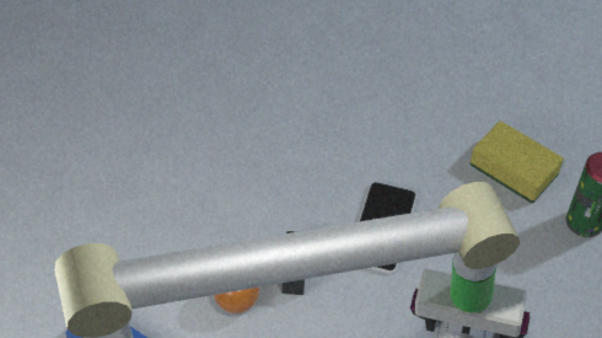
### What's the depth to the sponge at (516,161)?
about 157 centimeters

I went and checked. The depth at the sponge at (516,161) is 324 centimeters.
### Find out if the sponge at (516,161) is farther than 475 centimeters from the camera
no

